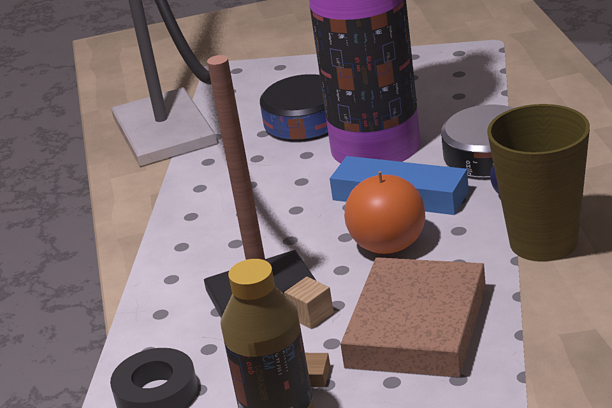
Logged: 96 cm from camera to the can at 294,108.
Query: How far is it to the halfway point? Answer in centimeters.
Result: 48 cm.
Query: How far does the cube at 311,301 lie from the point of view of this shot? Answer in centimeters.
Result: Roughly 77 cm.
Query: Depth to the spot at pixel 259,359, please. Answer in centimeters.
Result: Roughly 67.1 cm.
